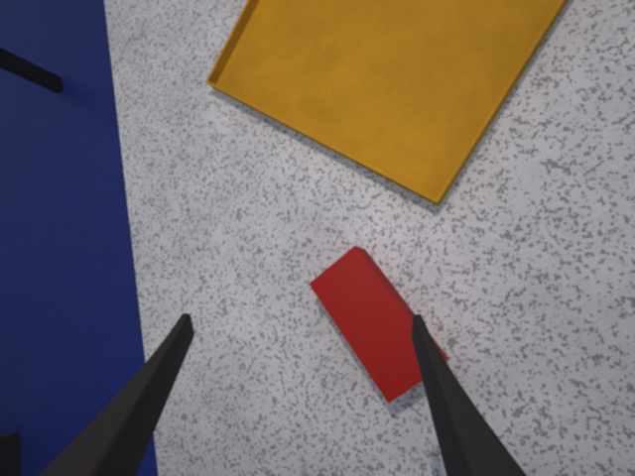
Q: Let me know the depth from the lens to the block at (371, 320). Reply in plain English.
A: The scene depth at the block at (371, 320) is 24.3cm.
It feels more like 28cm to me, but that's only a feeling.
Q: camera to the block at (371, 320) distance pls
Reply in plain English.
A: The camera is separated from the block at (371, 320) by 24.3cm.
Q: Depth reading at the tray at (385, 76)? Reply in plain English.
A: Measured from the camera, the tray at (385, 76) is 28.3cm away.
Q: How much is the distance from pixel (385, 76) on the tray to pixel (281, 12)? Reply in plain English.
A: The 3D distance between pixel (385, 76) on the tray and pixel (281, 12) comes to 12.7cm.
